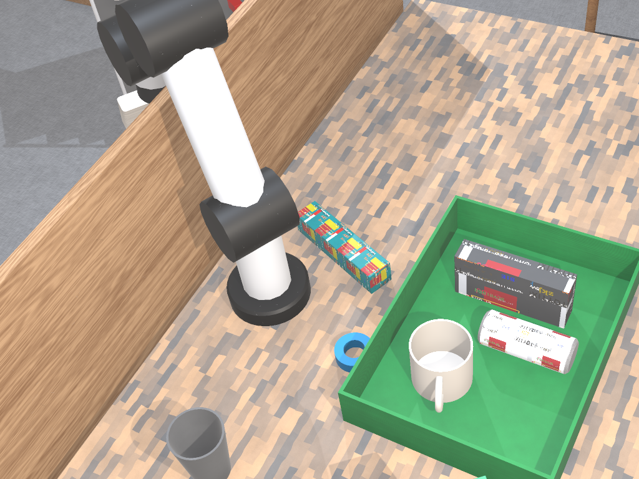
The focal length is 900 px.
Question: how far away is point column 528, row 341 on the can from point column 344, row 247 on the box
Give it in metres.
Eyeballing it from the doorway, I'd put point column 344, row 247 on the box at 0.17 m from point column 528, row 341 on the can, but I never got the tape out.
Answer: 0.33 m

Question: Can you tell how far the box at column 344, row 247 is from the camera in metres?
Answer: 1.44 m

